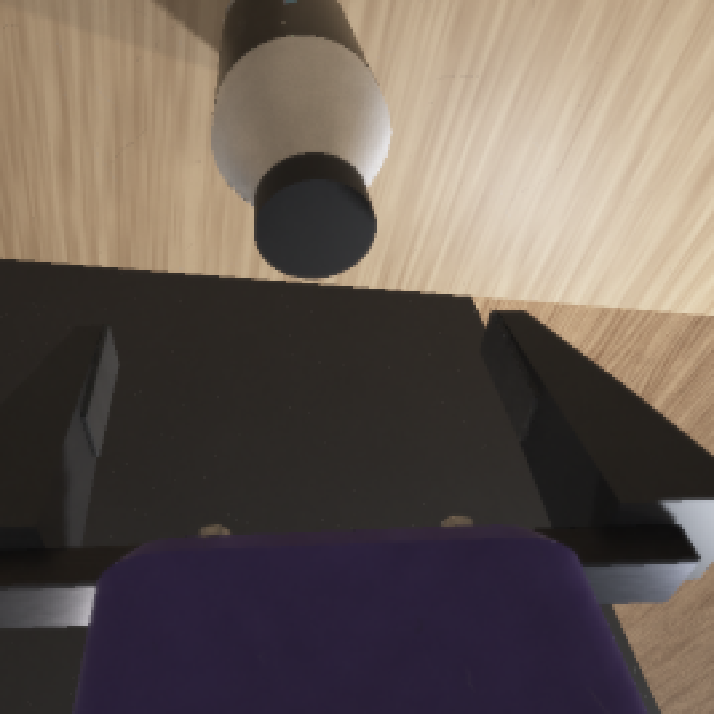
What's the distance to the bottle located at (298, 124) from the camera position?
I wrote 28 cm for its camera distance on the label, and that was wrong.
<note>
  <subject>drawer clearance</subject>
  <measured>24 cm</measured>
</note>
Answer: Approx. 14.6 cm
